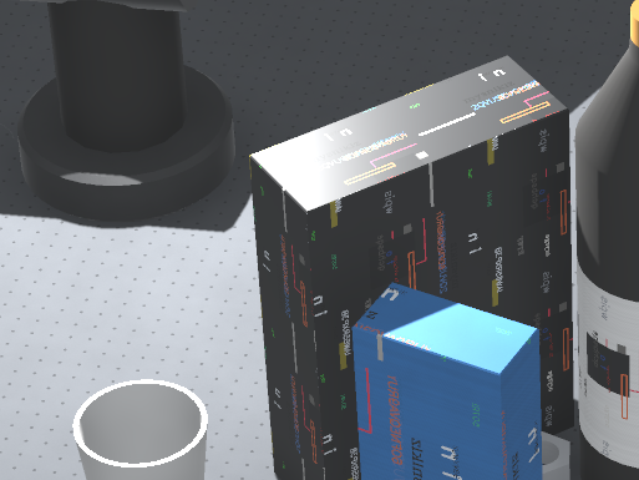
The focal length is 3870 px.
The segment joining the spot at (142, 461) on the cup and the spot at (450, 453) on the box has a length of 0.2 metres.
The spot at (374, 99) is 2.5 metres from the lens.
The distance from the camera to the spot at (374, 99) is 2.5 metres.
